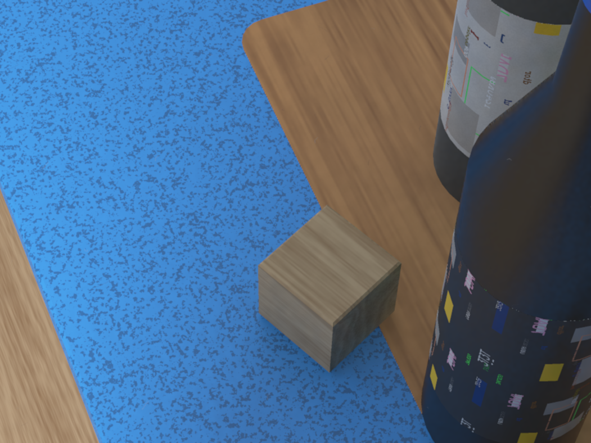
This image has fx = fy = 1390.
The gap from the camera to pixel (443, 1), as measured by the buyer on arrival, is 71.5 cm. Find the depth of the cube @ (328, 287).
57.1 cm
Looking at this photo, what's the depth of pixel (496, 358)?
49.1 cm
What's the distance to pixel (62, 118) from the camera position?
67.1 cm
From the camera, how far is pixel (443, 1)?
71.5 cm
